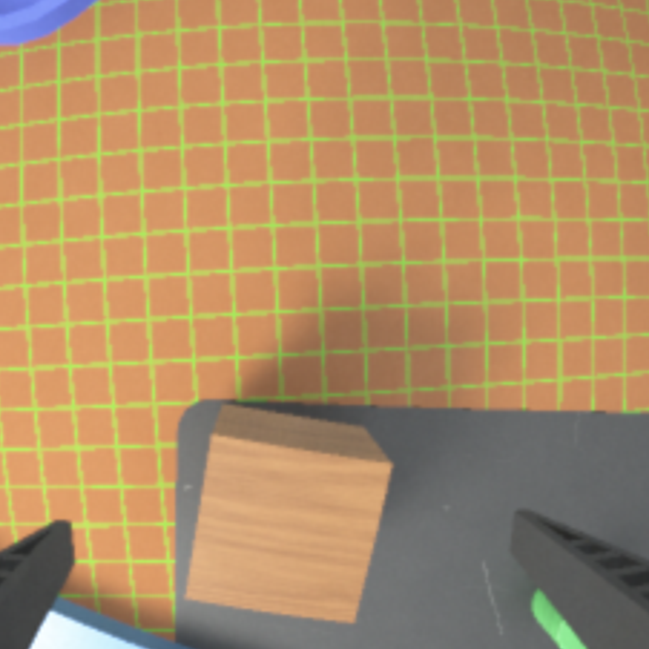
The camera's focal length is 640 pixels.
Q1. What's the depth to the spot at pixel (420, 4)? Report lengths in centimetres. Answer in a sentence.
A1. Relative to the camera, the spot at pixel (420, 4) sits at a depth of 22.6 centimeters.

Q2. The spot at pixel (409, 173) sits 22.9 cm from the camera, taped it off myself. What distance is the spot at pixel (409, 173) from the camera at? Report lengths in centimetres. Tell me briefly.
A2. The depth at the spot at pixel (409, 173) is 22.9 centimeters.

